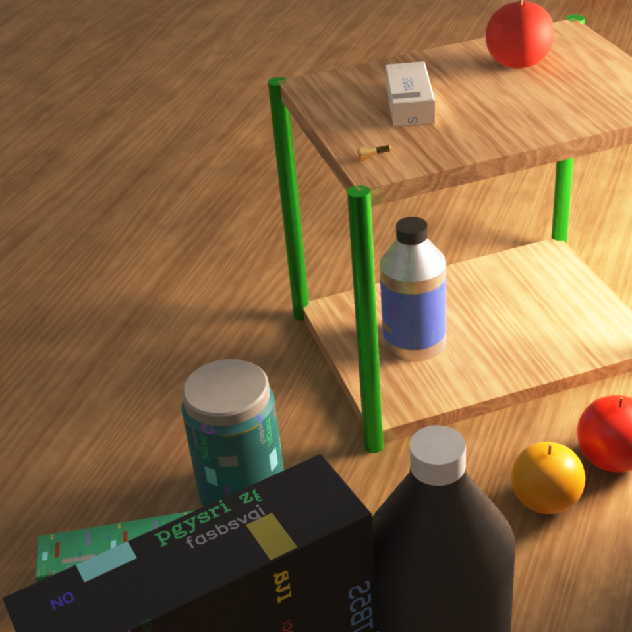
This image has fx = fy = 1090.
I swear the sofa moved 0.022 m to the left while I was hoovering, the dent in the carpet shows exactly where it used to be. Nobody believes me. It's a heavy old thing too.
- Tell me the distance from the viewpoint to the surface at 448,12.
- Approx. 1.85 m
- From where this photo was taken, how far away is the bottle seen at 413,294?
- Approx. 1.043 m
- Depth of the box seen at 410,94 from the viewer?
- Approx. 0.936 m
